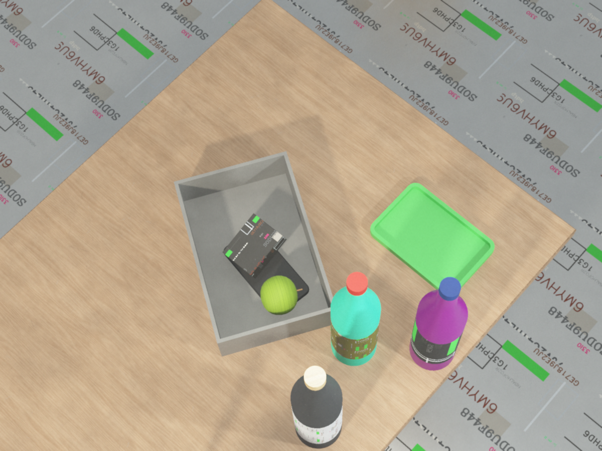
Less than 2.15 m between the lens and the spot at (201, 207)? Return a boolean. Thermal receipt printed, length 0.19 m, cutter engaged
true
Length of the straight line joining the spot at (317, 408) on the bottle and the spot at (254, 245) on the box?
0.37 m
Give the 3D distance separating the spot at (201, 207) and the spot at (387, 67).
1.29 m
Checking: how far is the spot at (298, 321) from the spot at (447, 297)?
0.32 m
